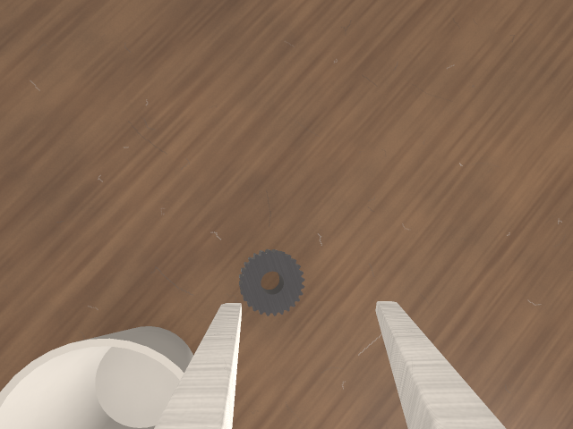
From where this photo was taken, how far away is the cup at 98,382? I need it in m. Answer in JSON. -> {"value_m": 0.23}
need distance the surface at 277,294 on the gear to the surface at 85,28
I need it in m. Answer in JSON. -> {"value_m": 0.2}
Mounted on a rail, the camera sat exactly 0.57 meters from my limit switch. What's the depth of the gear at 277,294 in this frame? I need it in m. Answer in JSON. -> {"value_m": 0.22}
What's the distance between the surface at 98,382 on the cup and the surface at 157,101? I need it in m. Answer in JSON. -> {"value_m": 0.17}
